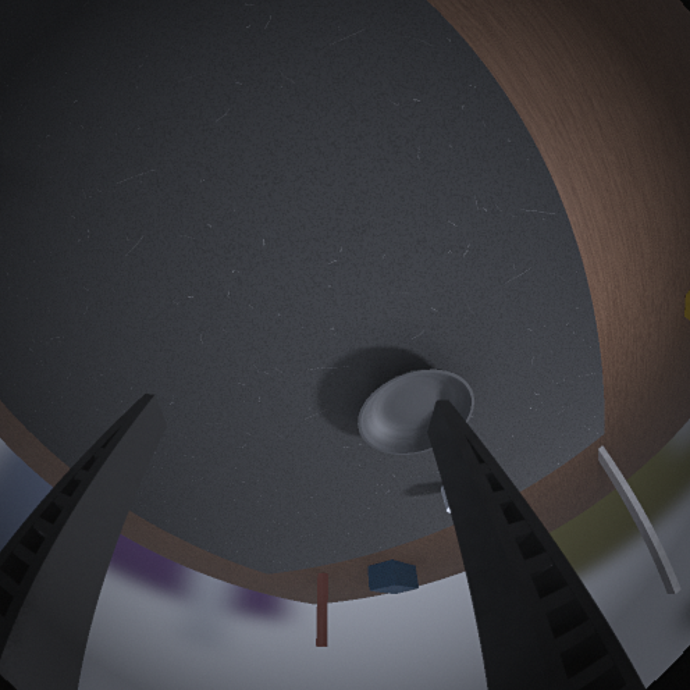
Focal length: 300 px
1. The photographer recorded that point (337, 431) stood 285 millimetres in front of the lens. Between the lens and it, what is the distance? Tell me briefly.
Depth: 285 millimetres.
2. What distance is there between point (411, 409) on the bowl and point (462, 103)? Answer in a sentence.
It comes to 253 millimetres.
